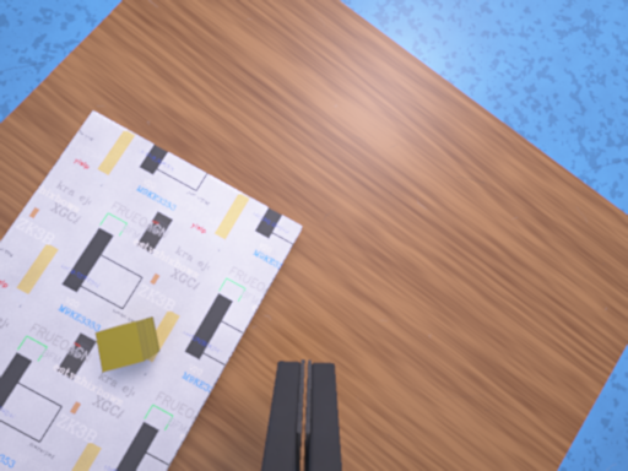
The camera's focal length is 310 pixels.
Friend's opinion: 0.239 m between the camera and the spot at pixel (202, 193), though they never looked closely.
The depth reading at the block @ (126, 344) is 0.144 m.
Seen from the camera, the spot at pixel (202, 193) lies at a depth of 0.173 m.
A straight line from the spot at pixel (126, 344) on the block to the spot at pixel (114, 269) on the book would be 0.043 m long.
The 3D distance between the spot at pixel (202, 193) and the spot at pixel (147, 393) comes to 0.107 m.
